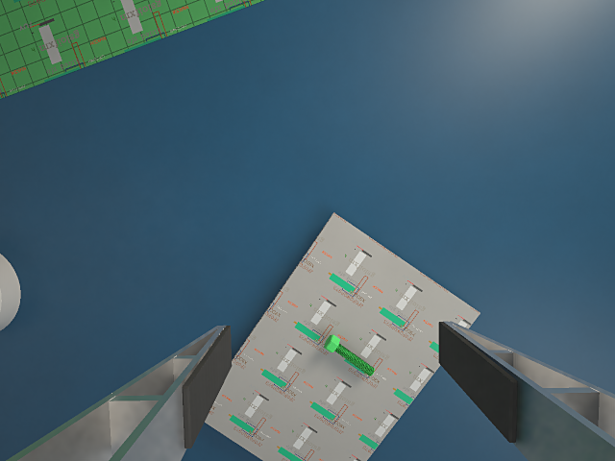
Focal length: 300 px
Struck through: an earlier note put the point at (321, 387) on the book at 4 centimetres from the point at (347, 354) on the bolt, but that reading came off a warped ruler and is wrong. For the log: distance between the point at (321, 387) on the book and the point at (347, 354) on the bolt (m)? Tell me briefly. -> Approximately 0.043 metres.
